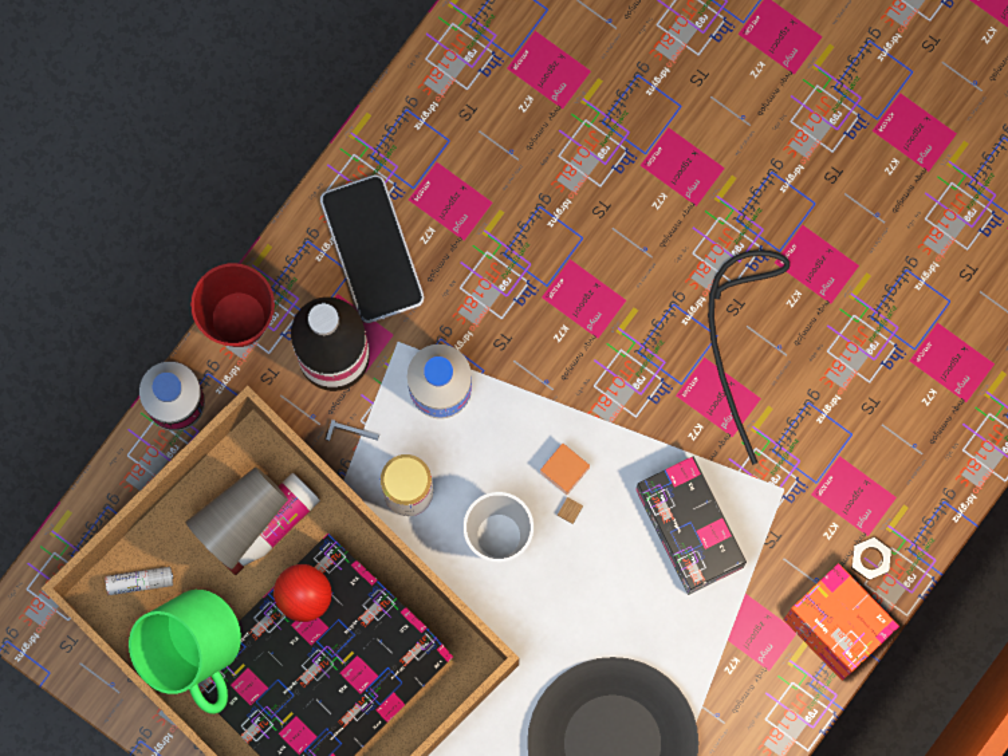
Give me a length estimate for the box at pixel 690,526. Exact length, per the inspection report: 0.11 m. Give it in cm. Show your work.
Actual size = 11.0 cm, as given
So the length is 11.0 cm.
